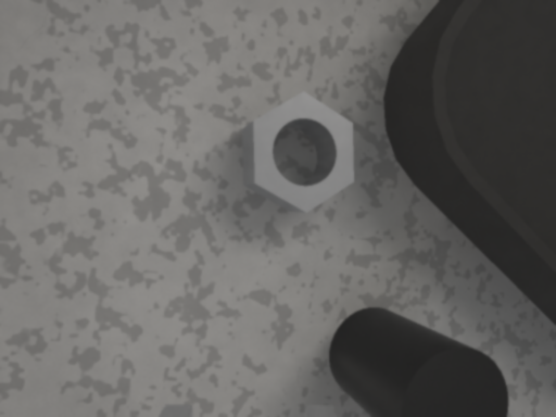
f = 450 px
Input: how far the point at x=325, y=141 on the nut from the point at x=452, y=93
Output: The distance is about 3 inches.
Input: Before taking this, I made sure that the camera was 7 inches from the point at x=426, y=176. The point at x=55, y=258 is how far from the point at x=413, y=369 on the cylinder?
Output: 5 inches
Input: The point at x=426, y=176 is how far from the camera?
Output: The camera is 7 inches from the point at x=426, y=176.
